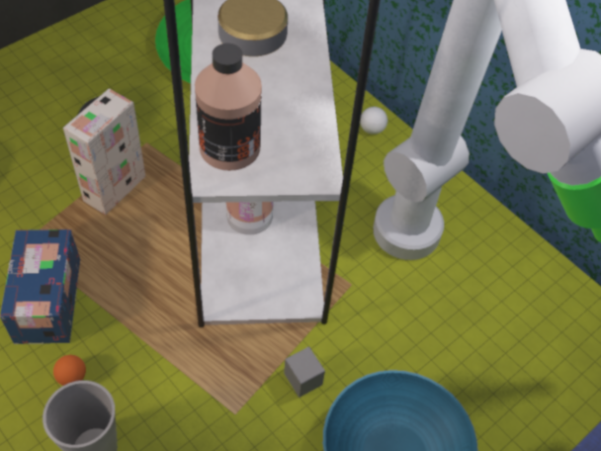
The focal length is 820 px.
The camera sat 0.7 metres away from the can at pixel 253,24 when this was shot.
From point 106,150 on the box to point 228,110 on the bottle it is 0.257 metres.
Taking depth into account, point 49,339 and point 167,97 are 0.334 metres apart.
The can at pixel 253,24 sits 0.7 metres from the camera.
